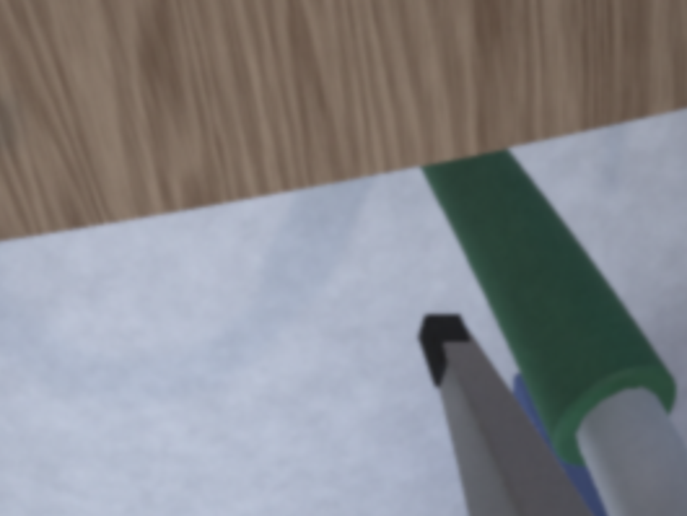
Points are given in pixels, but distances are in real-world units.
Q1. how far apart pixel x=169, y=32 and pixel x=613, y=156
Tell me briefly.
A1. The straight-line distance between pixel x=169, y=32 and pixel x=613, y=156 is 1089 millimetres.

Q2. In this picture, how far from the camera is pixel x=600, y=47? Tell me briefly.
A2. In camera coordinates, pixel x=600, y=47 has a depth of 327 millimetres.

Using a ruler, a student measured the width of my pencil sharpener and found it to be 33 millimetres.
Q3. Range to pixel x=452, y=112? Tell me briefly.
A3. The z-distance from the camera to pixel x=452, y=112 is 333 millimetres.

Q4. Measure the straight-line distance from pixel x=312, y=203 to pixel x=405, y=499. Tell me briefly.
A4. The straight-line distance between pixel x=312, y=203 and pixel x=405, y=499 is 841 millimetres.

